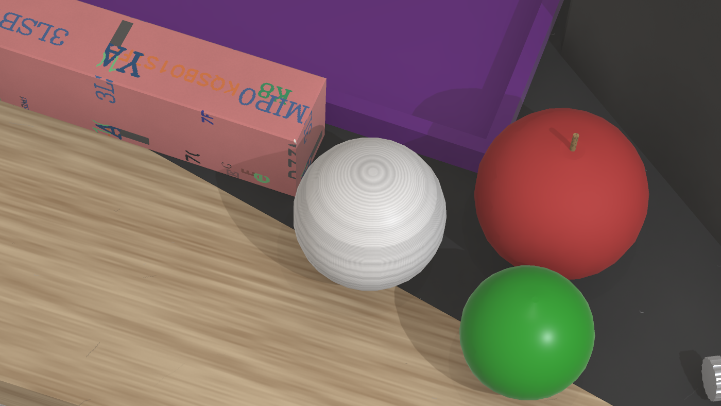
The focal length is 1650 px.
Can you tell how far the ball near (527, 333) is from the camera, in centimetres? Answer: Roughly 66.6 cm
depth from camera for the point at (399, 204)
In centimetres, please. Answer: Roughly 68.6 cm
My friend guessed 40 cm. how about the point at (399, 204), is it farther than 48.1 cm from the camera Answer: Yes
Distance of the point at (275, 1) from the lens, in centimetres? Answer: Roughly 81.8 cm
